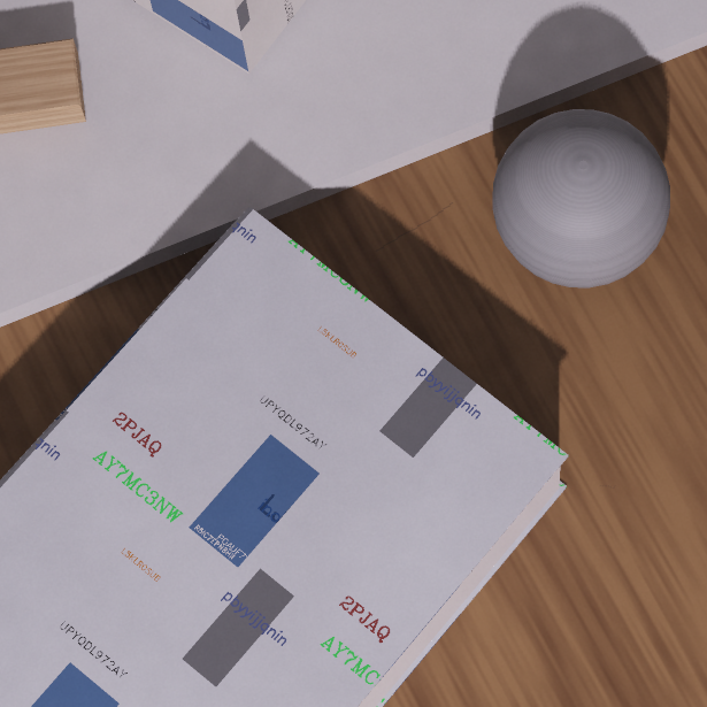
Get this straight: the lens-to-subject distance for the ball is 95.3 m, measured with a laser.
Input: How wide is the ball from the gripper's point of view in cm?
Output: 5.5 centimetres
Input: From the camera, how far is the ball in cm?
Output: 95.3 m can't be right. It looks like about 95.3 centimetres.
